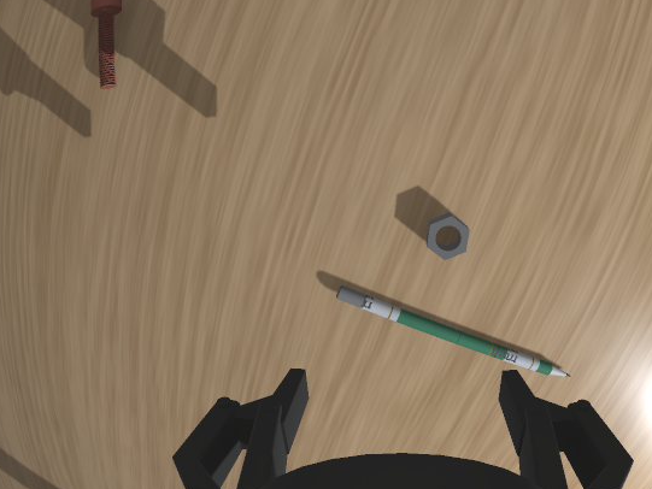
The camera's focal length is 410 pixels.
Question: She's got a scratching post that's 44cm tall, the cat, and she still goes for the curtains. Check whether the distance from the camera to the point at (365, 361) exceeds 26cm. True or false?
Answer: False

